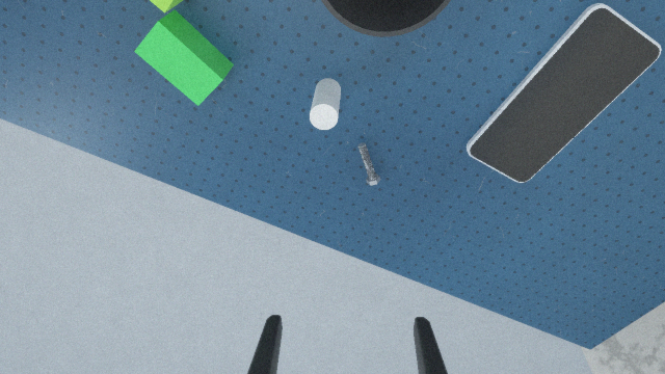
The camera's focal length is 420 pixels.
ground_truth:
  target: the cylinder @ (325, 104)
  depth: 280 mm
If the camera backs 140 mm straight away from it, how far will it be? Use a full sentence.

That comes to 420 mm.

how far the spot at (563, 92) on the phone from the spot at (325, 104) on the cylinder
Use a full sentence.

Measured in 3D, the distance from the spot at (563, 92) on the phone to the spot at (325, 104) on the cylinder is 173 mm.

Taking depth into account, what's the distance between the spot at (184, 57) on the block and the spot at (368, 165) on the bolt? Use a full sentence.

The straight-line distance between the spot at (184, 57) on the block and the spot at (368, 165) on the bolt is 160 mm.

